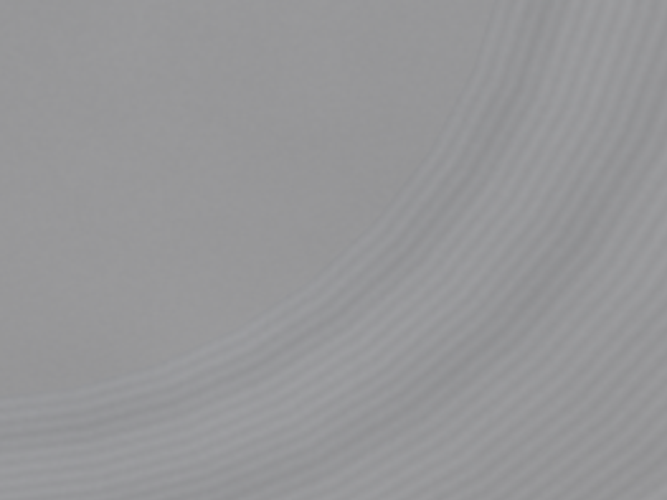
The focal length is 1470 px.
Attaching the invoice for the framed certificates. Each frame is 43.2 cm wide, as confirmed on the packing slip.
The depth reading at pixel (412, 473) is 16.3 cm.
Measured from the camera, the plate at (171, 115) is 14.5 cm away.
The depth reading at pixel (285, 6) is 14 cm.
